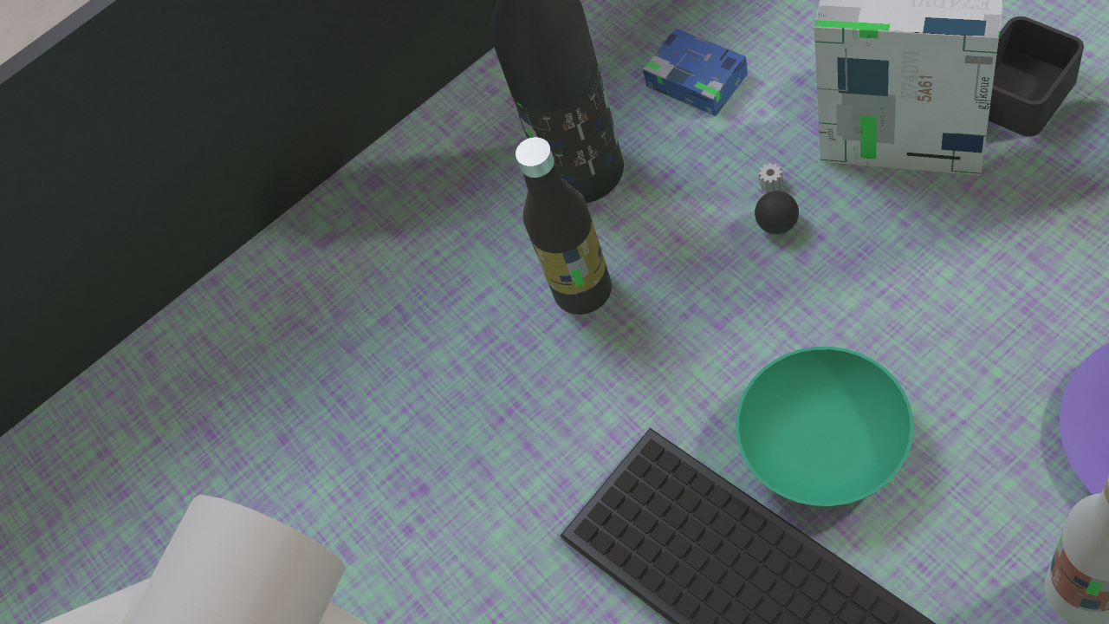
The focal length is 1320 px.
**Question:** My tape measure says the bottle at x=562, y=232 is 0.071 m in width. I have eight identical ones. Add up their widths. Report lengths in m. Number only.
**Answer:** 0.568

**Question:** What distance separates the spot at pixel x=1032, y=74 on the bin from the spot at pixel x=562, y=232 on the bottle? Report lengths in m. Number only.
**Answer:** 0.654

